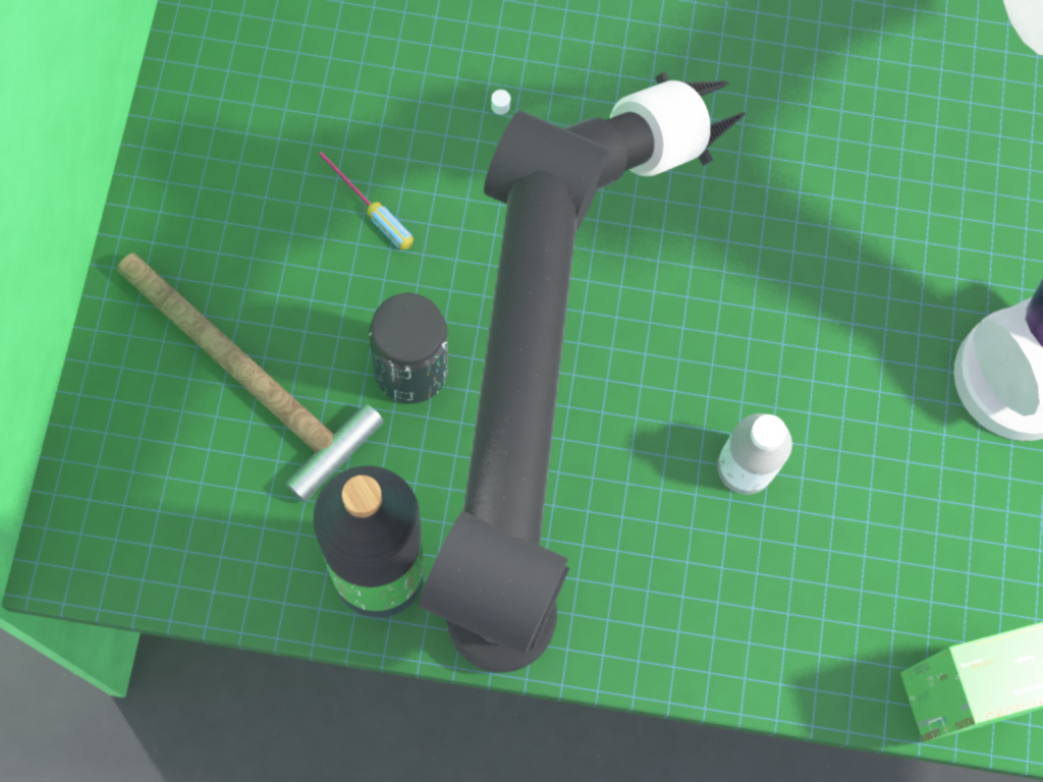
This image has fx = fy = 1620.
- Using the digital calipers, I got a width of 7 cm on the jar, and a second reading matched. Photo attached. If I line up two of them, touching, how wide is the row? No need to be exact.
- 14 cm
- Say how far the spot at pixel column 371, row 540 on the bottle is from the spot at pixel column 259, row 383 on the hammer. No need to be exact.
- 33 cm
